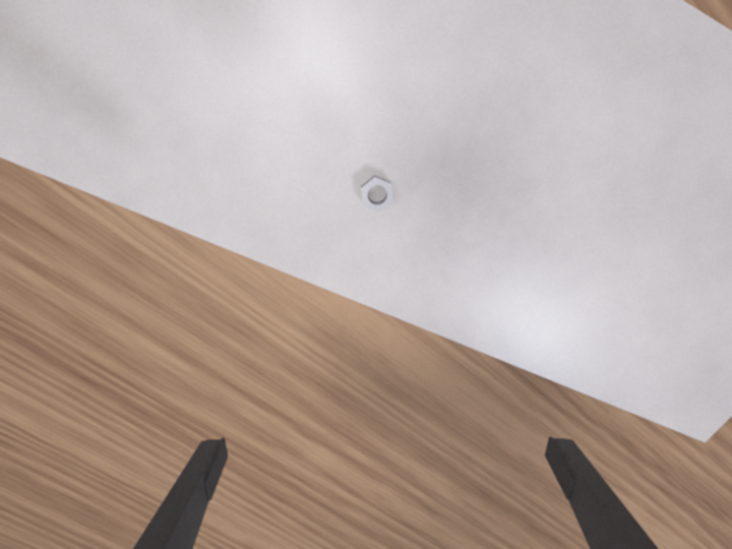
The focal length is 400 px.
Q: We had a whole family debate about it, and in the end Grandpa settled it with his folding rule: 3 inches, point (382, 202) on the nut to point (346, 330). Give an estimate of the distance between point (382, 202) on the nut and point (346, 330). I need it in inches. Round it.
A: 3
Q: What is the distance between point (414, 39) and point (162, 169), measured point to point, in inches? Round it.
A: 5
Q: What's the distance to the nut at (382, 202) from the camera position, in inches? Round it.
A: 7
